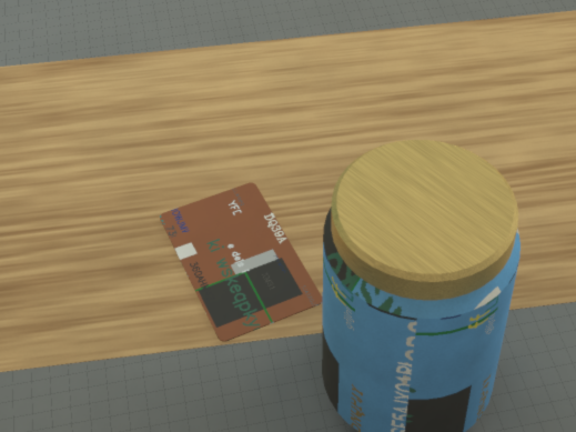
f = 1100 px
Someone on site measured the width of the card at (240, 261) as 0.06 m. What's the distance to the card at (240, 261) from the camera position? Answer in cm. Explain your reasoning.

Actual size = 6.0 cm (from the question)
Edge pixels: (192, 283), (287, 236)
Size in the image = sqrt((287 - 192)**2 + (283 - 236)**2) = 106 px
Depth = focal length * actual size / size in the image = 1100 * 6.0 / 106 = 62.3 cm
